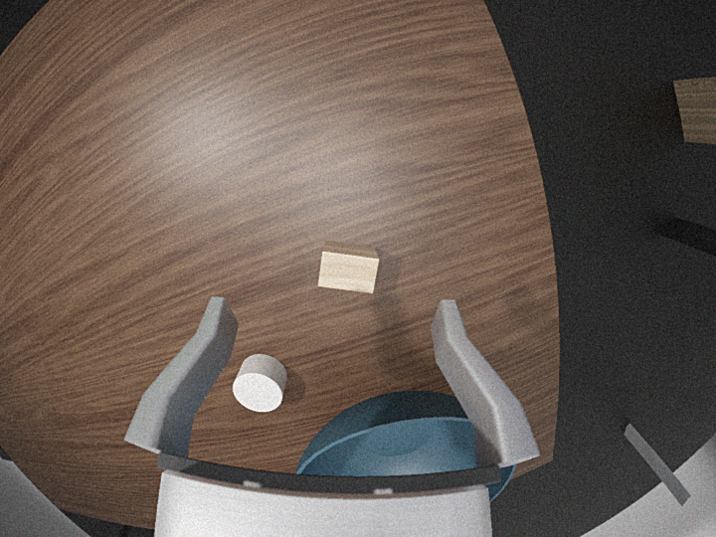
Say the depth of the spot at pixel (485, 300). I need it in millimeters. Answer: 263
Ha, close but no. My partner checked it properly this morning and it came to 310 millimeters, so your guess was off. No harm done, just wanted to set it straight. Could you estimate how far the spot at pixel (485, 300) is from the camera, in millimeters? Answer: 310
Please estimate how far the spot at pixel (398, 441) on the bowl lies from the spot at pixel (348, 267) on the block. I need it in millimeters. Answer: 248
